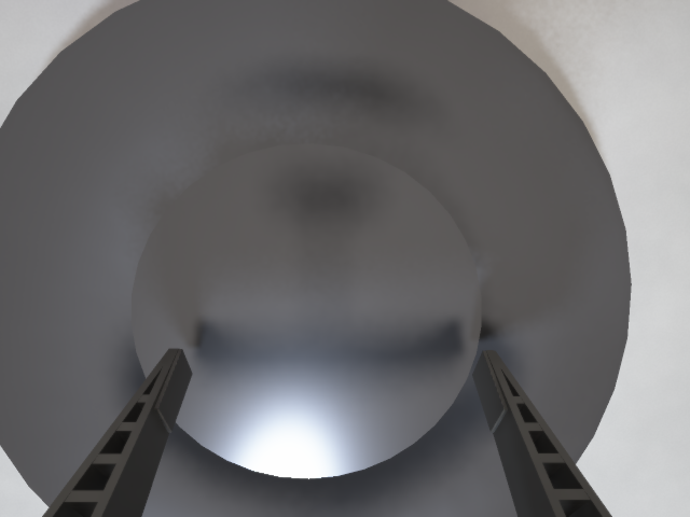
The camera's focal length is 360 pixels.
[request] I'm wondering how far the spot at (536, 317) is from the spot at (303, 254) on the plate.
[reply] About 8.8cm.
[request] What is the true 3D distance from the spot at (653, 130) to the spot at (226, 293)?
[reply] About 16.8cm.
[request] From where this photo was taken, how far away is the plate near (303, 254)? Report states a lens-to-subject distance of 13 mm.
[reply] That 13 mm doesn't fit this picture. I'd estimate 13.2cm.
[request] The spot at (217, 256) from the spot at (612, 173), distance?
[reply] About 14.9cm.
